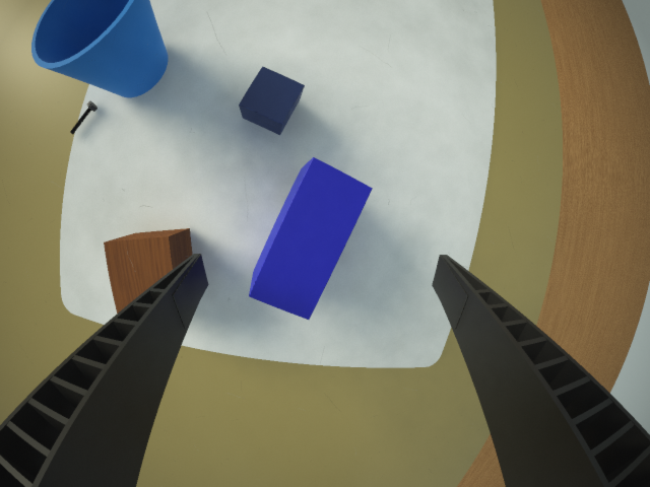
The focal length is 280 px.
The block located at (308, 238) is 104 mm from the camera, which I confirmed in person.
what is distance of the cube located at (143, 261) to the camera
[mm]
99 mm
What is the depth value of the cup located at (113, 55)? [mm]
66 mm
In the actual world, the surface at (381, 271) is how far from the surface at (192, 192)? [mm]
111 mm
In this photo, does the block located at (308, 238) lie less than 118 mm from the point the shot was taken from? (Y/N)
Y
